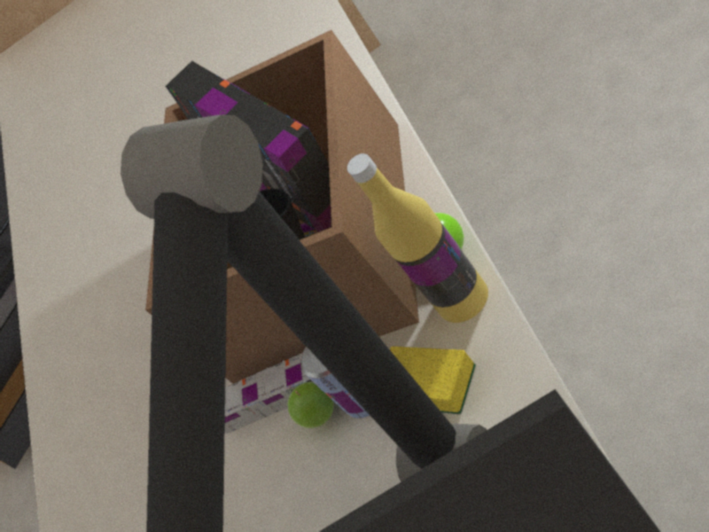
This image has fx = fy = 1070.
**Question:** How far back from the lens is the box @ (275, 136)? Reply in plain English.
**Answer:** About 4.6 feet from the camera.

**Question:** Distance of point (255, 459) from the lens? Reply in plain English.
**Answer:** Depth: 4.8 feet.

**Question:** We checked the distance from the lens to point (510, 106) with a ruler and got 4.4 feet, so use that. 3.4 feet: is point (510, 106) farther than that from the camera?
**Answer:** Yes

